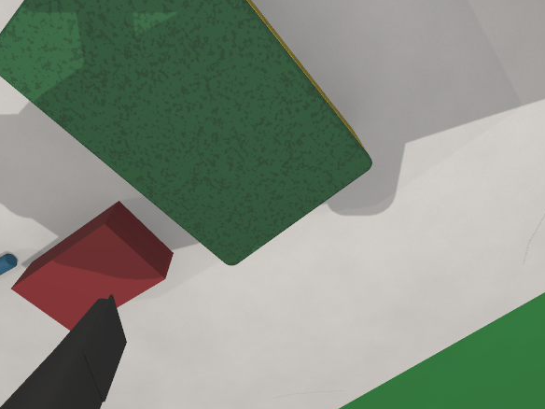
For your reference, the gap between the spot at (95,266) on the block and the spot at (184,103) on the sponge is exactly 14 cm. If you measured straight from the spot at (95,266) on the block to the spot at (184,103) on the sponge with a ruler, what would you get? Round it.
14 cm
